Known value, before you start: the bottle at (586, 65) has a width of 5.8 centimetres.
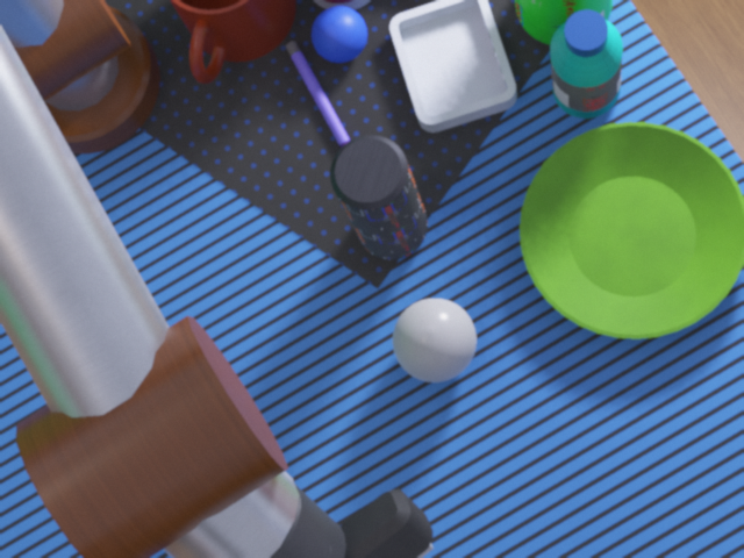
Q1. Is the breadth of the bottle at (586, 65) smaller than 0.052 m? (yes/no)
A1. No

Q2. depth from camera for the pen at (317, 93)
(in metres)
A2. 1.359 m from the camera.

